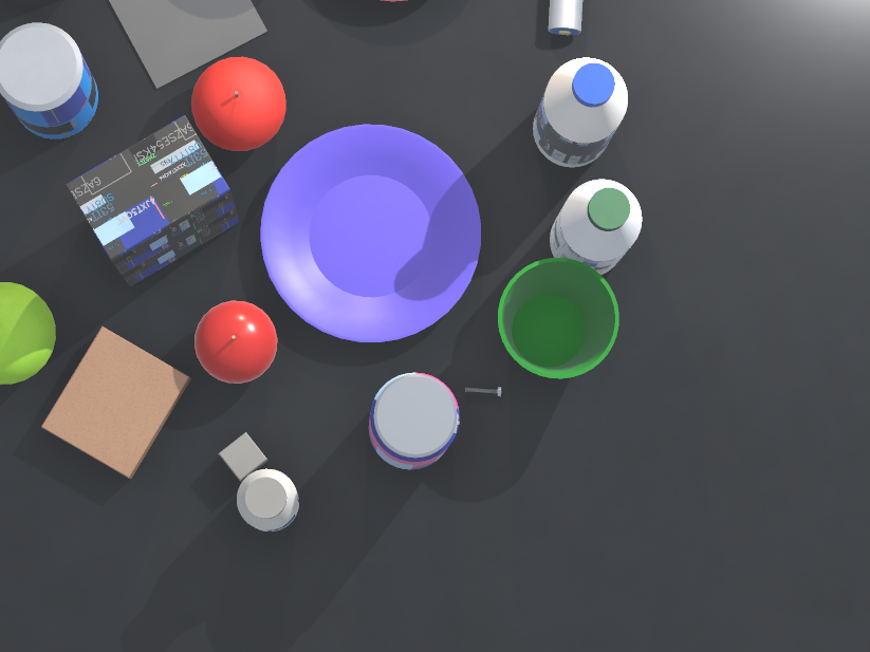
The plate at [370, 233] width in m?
0.17 m.
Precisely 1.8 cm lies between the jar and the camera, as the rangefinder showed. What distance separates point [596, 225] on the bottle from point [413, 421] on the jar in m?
0.19 m.
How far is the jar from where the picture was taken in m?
Roughly 1.77 m. The 1.8 cm figure must have the wrong number or unit.
